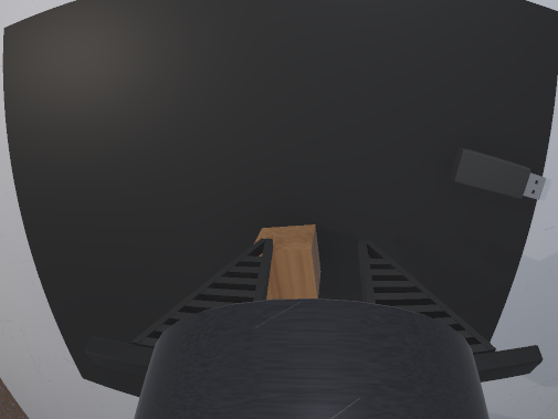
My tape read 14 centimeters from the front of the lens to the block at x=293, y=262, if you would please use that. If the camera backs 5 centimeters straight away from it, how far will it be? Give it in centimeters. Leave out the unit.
19
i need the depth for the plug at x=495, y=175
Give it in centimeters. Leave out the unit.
13
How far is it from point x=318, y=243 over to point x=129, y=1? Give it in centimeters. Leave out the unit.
15.7
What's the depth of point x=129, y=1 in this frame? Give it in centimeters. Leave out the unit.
13.6
